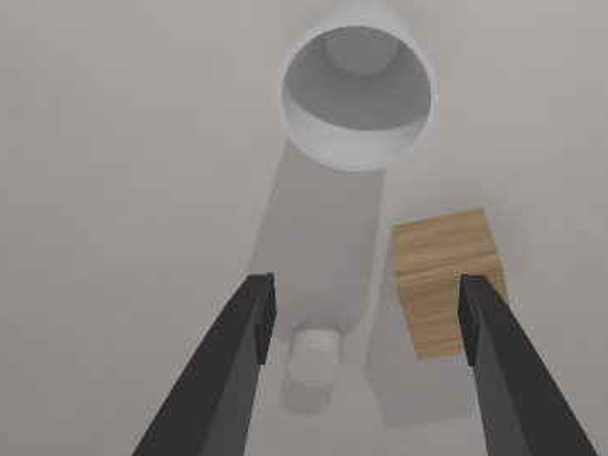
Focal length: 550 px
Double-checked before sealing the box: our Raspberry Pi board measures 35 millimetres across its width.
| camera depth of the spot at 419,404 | 448 millimetres |
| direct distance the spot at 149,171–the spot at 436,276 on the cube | 185 millimetres |
